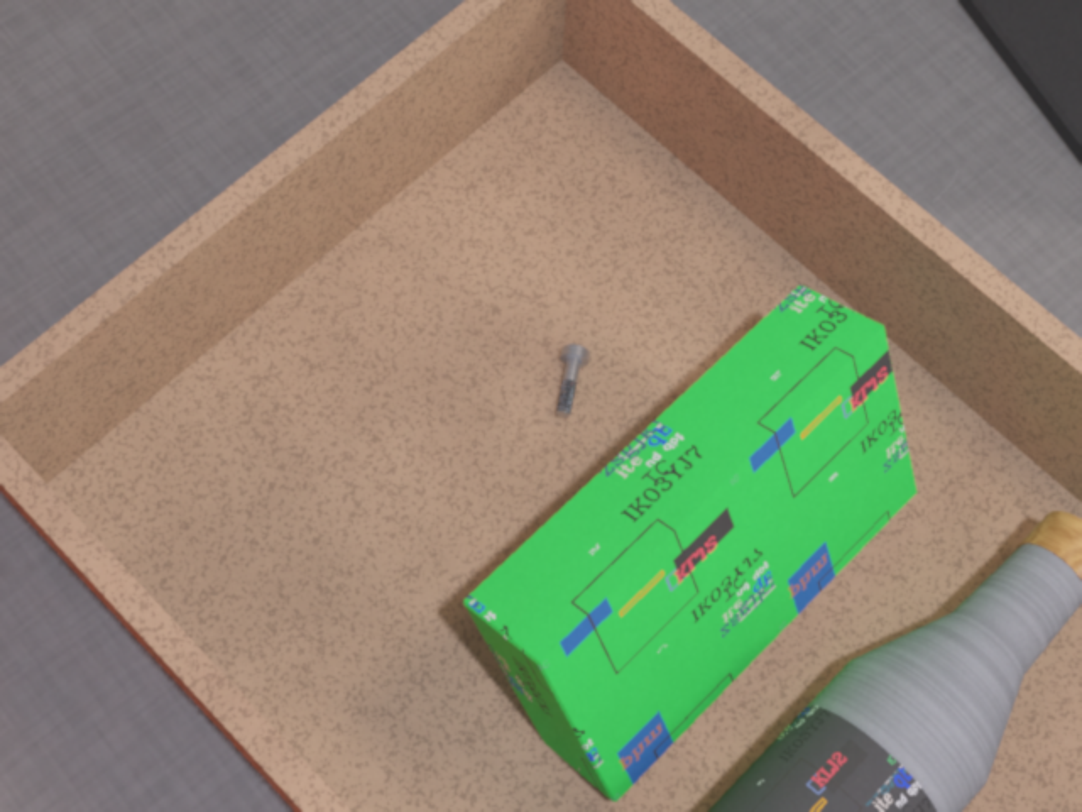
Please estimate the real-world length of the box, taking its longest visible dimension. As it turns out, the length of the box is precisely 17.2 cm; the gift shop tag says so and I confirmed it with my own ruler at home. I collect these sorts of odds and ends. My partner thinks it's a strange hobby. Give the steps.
Physical size = 17.2 cm, as given
There's nothing to calculate: the length is 17.2 cm.
